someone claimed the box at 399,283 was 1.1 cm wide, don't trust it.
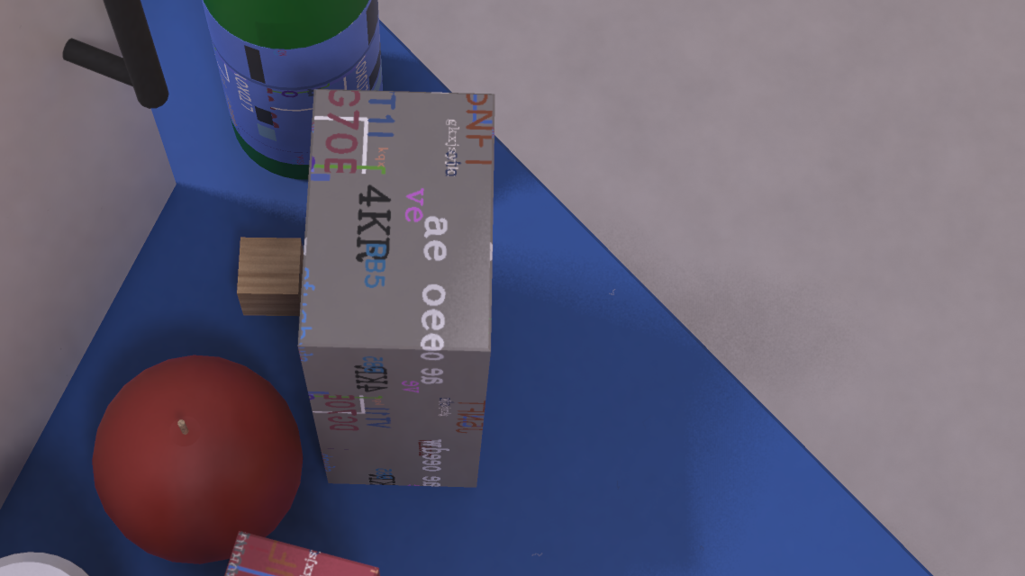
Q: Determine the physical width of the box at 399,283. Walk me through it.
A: Distance ≈ 51.3 cm
Endpoints: (301, 285), (491, 290)
Span in the image = √((491 − 301)² + (290 − 285)²) = 190 px
Focal length ≈ 1620 px
Physical span = distance × span in the image / focal length = 51.3 × 190 / 1620 = 6.0 cm
